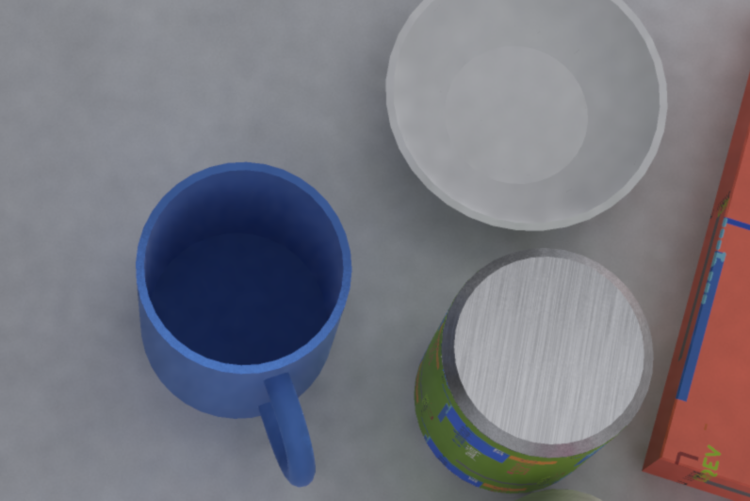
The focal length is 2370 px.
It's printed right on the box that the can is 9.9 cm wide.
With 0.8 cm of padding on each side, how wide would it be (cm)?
It works out to 11.5 cm.
